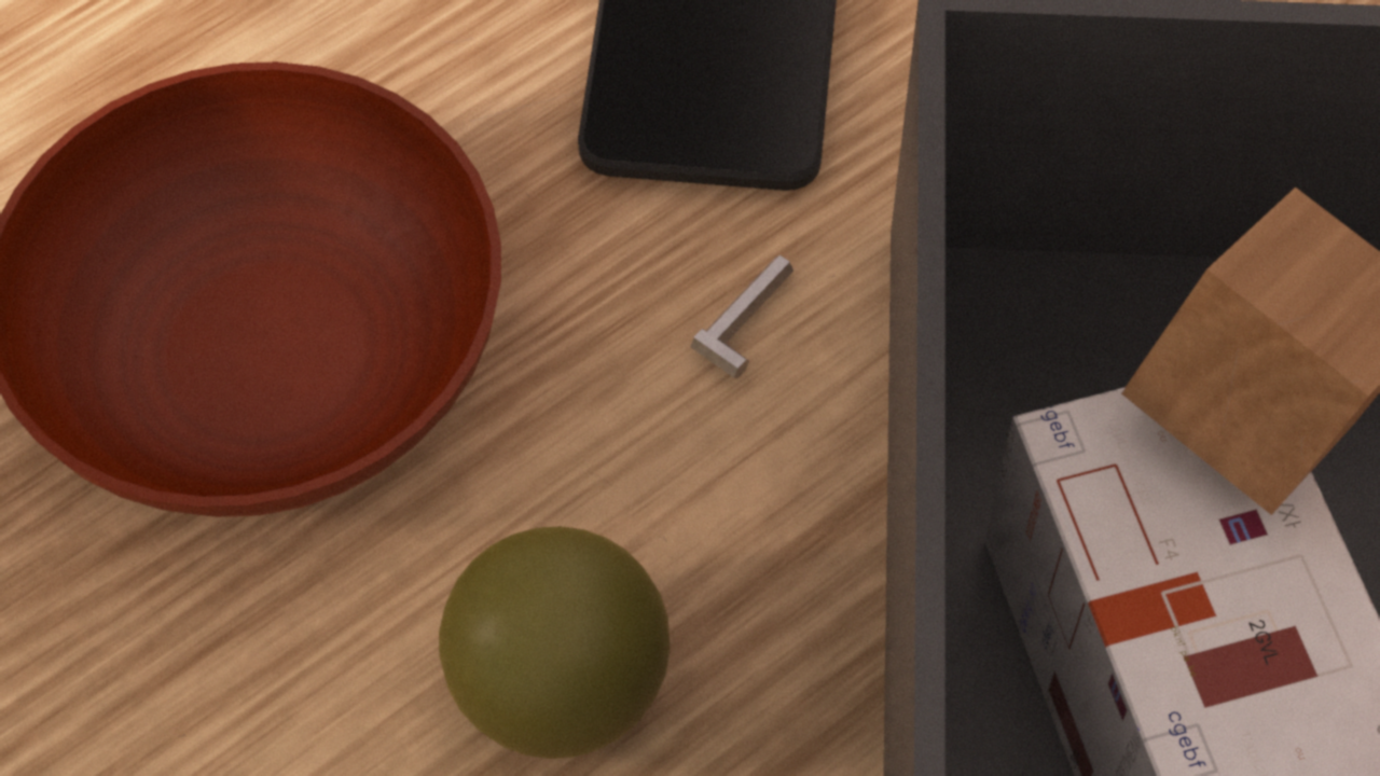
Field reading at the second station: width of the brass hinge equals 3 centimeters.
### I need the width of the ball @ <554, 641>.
6 centimeters

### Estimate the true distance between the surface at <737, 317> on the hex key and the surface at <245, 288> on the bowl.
15 centimeters

